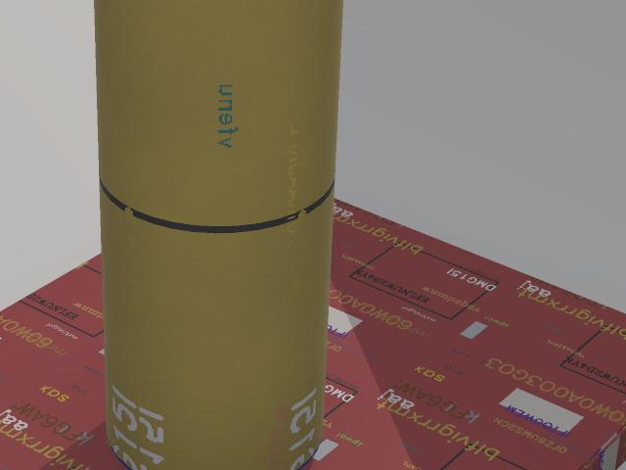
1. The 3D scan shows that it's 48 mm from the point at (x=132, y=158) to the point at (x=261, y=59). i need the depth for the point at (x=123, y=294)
about 505 mm
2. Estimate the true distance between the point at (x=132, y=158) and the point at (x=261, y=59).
48 mm
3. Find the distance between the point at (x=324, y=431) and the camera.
about 566 mm
